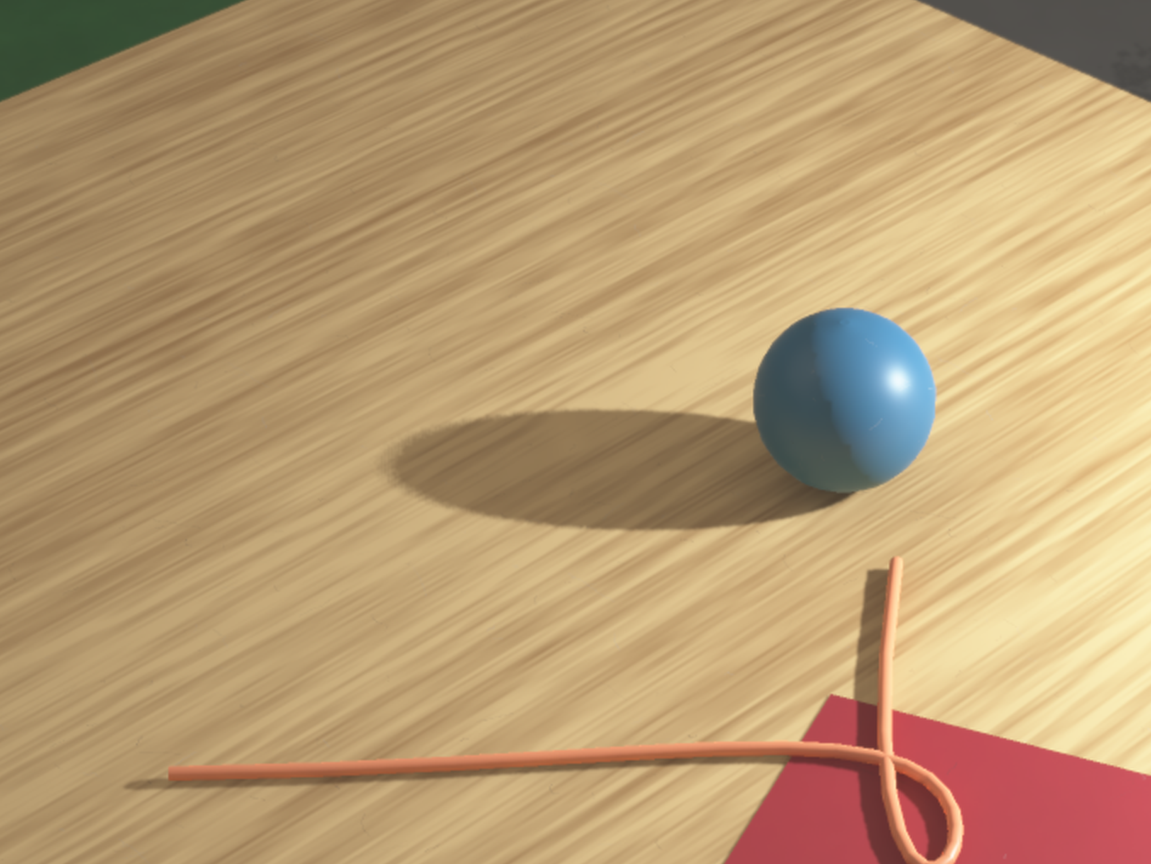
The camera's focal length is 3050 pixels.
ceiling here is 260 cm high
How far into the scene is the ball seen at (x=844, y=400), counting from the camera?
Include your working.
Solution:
Actual size ≈ 6.4 cm
Opposite edges: (754, 399), (934, 399)
Apparent size = 934 − 754 = 180 px
Distance = focal length × actual size / apparent size = 3050 × 6.4 / 180 = 108.4 cm
